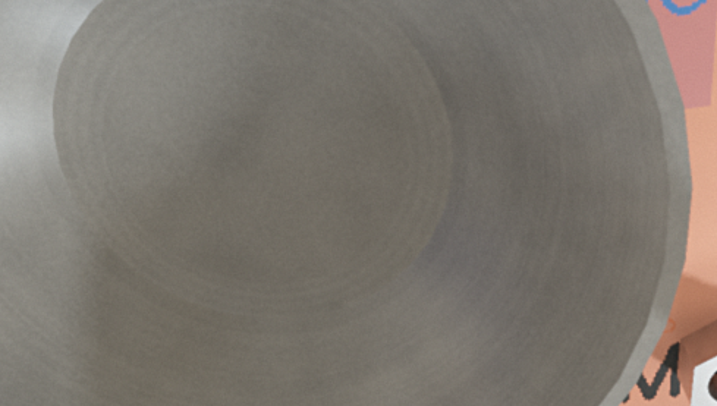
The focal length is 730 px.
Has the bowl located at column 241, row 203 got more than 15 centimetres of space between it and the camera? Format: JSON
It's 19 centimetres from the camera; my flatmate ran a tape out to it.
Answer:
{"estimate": true}
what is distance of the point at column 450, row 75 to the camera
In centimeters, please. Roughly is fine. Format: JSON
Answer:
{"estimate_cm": 17}
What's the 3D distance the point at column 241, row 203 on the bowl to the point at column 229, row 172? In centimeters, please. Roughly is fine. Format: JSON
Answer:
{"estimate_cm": 1}
